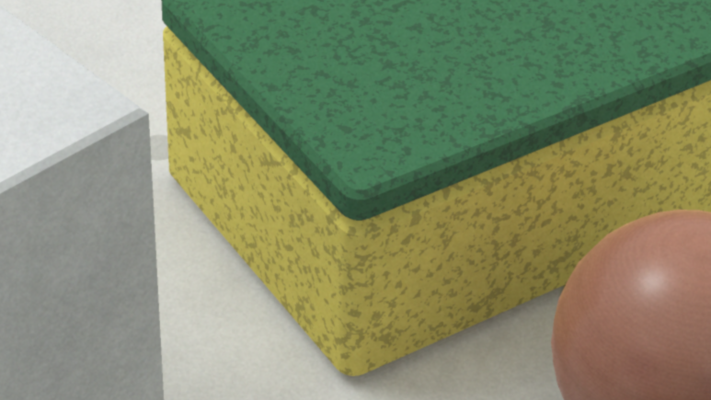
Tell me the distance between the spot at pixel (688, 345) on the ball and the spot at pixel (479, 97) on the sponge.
5.4cm.
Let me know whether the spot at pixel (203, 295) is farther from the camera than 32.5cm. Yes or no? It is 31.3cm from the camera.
No.
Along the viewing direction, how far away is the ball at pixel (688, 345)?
26.2cm.
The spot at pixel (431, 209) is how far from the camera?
28.4cm.
